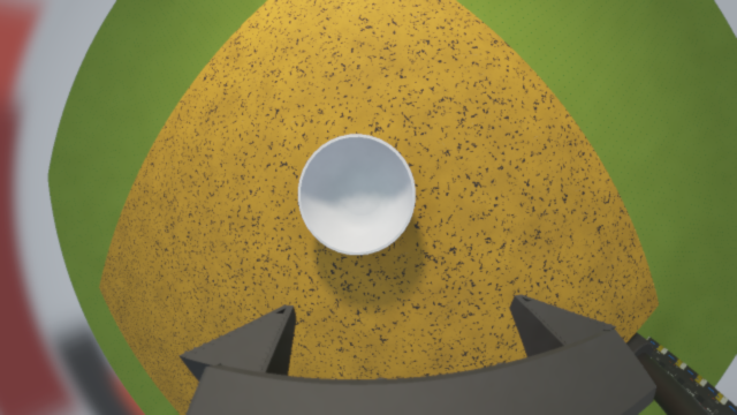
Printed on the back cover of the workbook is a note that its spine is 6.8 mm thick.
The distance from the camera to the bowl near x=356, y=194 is 328 mm.
